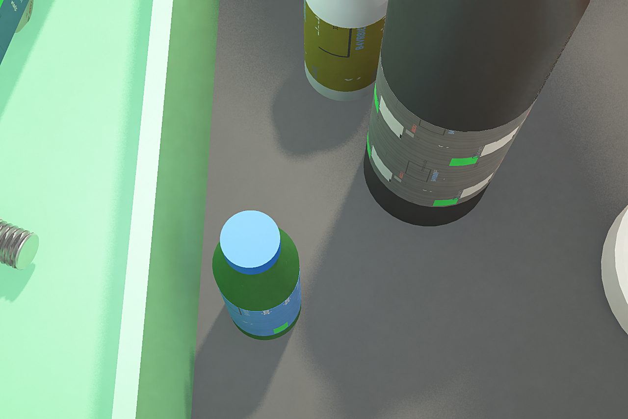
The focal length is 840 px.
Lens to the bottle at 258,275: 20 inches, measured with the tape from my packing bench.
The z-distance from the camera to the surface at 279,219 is 27 inches.
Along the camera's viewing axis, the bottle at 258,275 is 20 inches out.
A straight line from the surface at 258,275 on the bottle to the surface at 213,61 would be 11 inches long.
